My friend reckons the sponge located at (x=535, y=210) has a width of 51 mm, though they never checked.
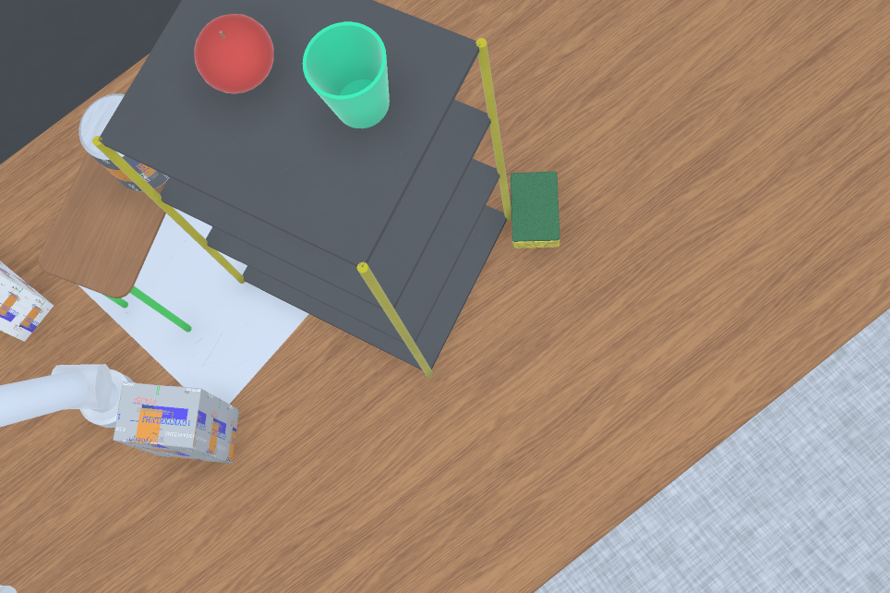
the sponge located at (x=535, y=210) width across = 55 mm
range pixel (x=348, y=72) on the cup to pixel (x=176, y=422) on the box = 497 mm
